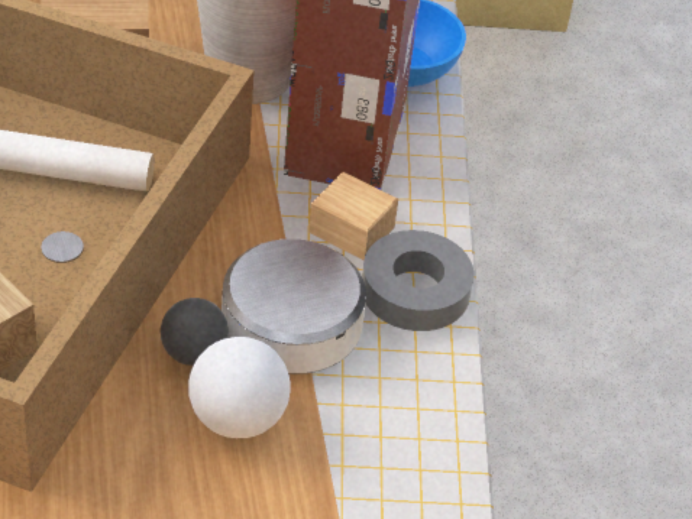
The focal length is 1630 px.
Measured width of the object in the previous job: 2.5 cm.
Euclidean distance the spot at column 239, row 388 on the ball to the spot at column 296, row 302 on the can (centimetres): 8.6
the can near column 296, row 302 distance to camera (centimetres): 95.1
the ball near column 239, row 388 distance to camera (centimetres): 88.3
